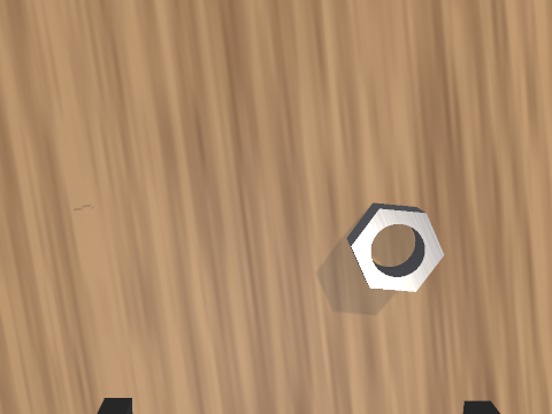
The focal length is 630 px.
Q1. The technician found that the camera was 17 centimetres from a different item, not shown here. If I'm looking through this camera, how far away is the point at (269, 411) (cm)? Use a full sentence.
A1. The camera sees the point at (269, 411) at a depth of 16.7 centimetres.

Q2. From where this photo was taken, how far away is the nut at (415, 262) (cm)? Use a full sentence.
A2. Relative to the camera, the nut at (415, 262) sits at a depth of 15.4 centimetres.

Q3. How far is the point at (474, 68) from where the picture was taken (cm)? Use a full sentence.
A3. The depth at the point at (474, 68) is 15.4 centimetres.

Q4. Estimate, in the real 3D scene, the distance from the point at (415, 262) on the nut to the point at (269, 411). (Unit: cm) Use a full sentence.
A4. A string stretched from the point at (415, 262) on the nut to the point at (269, 411) would measure 5.5 centimetres.

